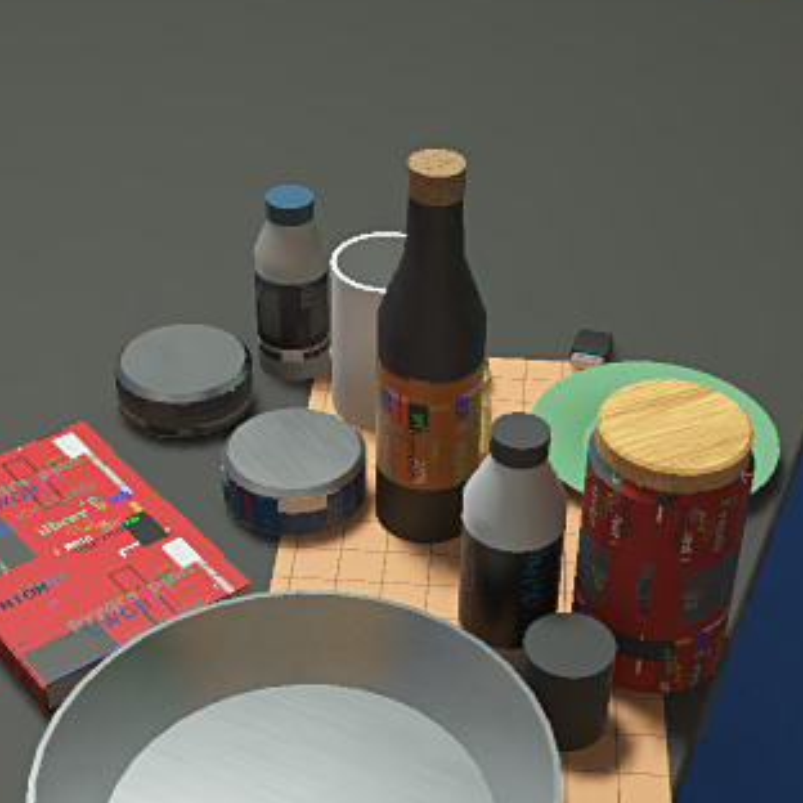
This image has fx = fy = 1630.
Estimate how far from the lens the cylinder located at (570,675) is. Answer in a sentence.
Seen from the camera, the cylinder located at (570,675) lies at a depth of 78.8 centimeters.

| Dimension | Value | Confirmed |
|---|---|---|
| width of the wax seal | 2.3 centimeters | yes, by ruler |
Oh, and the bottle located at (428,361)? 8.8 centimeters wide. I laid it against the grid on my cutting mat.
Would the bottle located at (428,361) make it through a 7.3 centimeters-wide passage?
nope

